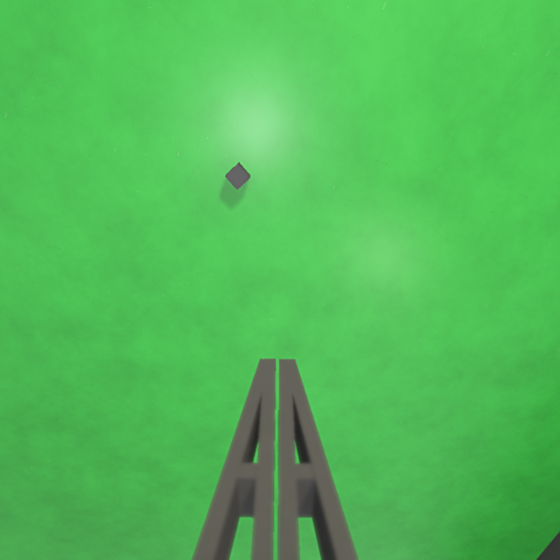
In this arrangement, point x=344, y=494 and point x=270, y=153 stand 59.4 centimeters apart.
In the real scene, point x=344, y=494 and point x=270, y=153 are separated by 59.4 centimeters, point to point.
